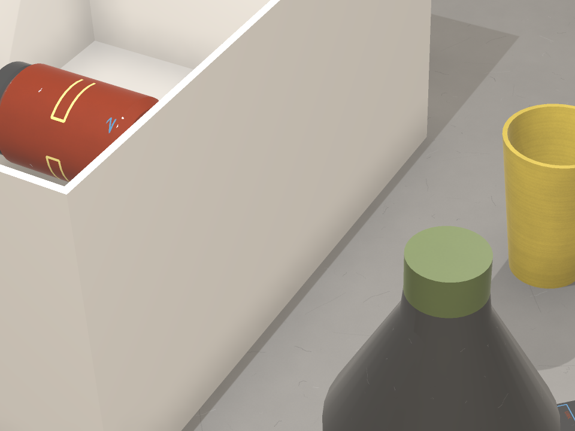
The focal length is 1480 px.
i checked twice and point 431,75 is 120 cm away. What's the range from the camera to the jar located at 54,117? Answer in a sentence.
The camera sees the jar located at 54,117 at a depth of 104.5 cm.

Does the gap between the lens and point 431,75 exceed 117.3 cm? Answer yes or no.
Yes.

